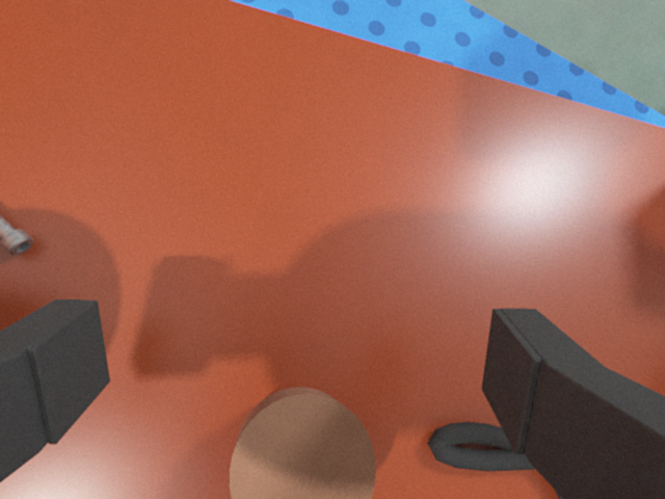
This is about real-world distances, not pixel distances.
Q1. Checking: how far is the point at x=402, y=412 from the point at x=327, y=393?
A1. 2.7 centimetres

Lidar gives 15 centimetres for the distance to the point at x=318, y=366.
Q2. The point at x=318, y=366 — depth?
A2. 15 centimetres

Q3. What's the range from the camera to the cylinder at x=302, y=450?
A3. 12.2 centimetres

